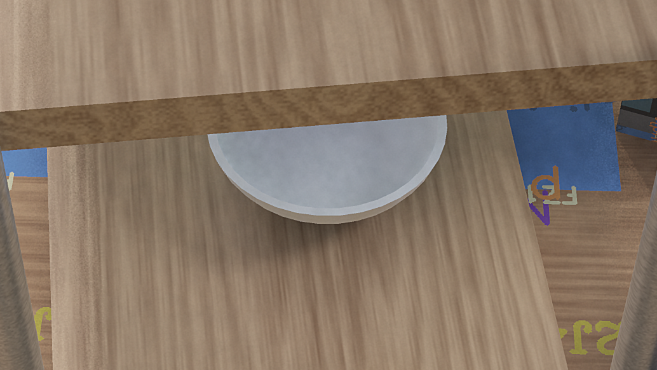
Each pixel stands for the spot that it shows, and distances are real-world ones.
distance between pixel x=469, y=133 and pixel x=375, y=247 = 2.4 in
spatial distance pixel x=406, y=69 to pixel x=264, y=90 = 1.2 in
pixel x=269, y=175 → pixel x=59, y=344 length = 3.7 in
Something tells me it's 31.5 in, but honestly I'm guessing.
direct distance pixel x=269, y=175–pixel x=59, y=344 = 3.7 in
